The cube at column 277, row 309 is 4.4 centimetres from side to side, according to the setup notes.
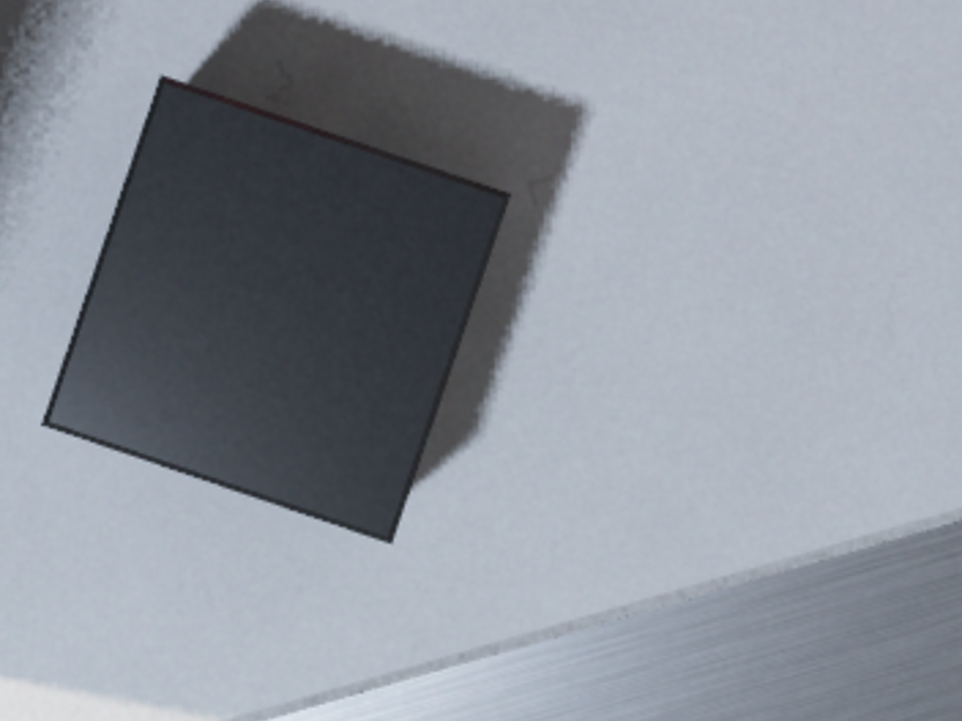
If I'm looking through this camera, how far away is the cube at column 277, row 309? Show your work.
Actual size = 4.4 cm (your figure)
Edge pixels: (103, 250), (450, 368)
Size in pixels = √((450 − 103)² + (368 − 250)²) = 367 px
Focal length ≈ 3170 px
Distance from the camera = focal length × actual size / size in pixels = 3170 × 4.4 / 367 = 38.0 cm
